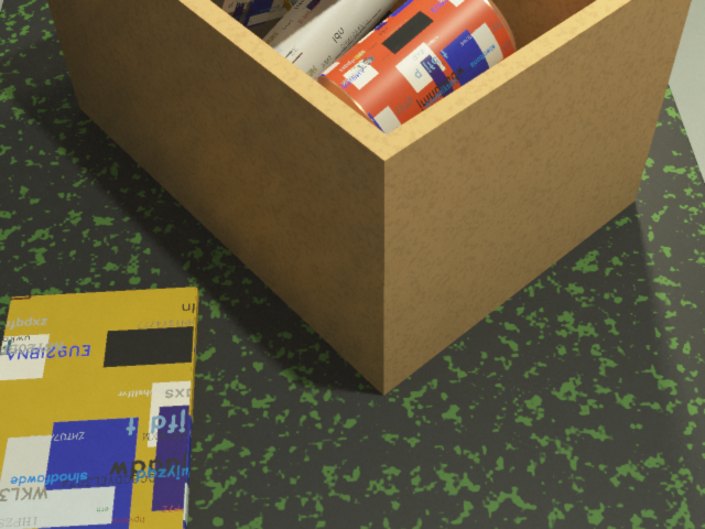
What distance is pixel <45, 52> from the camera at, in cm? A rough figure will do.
about 91cm
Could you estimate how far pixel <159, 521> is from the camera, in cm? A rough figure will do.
about 62cm
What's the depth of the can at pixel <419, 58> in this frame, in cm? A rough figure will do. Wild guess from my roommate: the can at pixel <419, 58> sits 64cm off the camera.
about 61cm
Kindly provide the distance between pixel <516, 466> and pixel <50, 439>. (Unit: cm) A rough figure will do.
about 30cm
